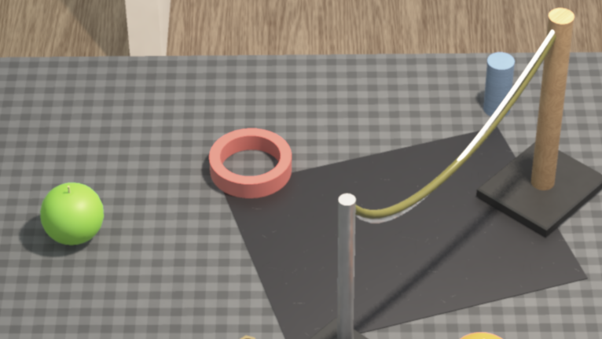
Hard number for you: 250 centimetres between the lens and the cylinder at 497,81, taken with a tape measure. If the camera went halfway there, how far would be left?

125 centimetres

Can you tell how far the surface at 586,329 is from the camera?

about 226 centimetres

